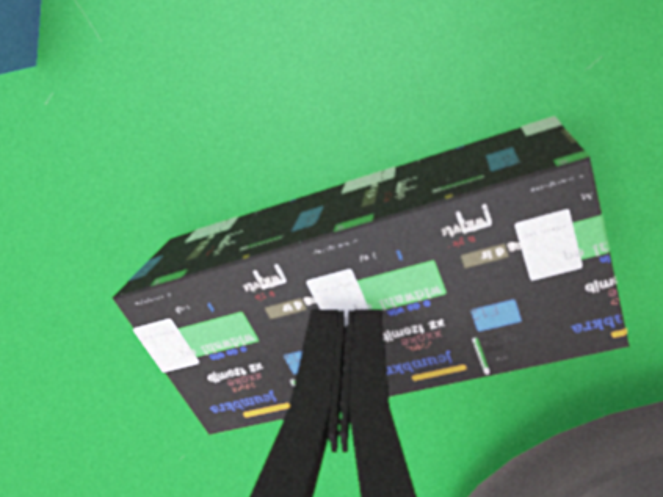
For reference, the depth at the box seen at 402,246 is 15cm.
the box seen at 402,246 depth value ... 15cm.
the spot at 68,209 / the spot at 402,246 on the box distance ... 15cm.
